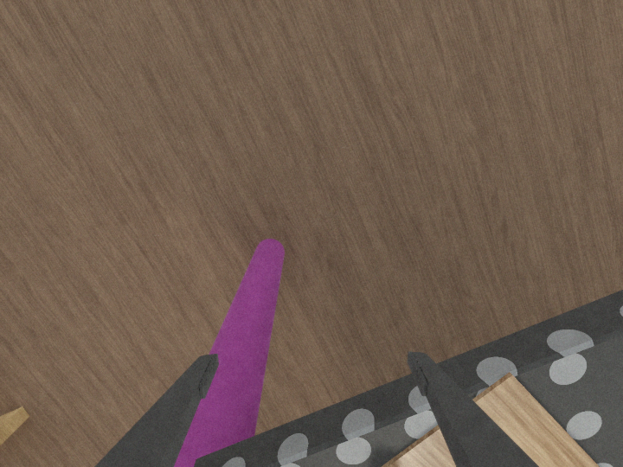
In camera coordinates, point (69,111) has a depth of 90 centimetres.
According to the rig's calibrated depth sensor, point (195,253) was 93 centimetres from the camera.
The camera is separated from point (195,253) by 93 centimetres.
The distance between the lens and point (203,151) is 86 centimetres.
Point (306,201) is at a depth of 90 centimetres.
